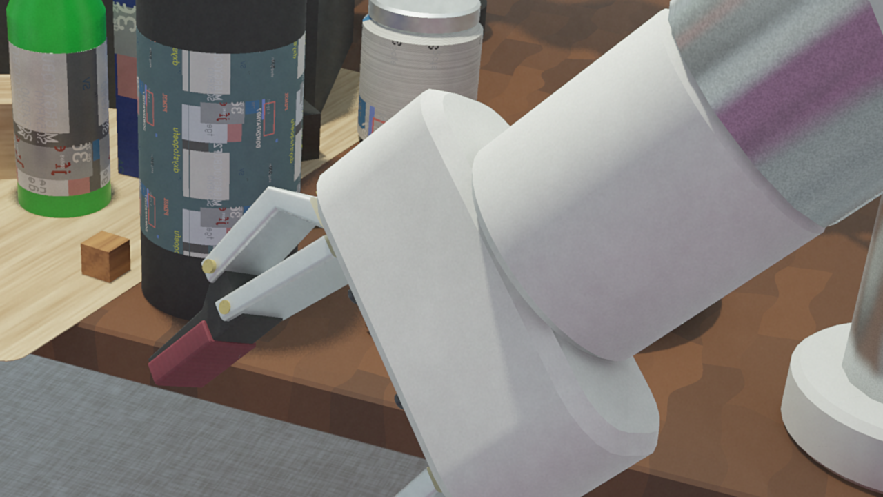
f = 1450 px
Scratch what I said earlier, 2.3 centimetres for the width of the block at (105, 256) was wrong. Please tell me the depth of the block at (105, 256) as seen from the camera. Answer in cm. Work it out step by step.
Actual span: about 2.7 cm
Edges: (81, 257), (129, 256)
Span in the image = sqrt((129 - 81)^2 + (257 - 256)^2) = 48 px
Depth = focal length * actual span / span in the image = 1450 * 2.7 / 48 = 81.6 cm
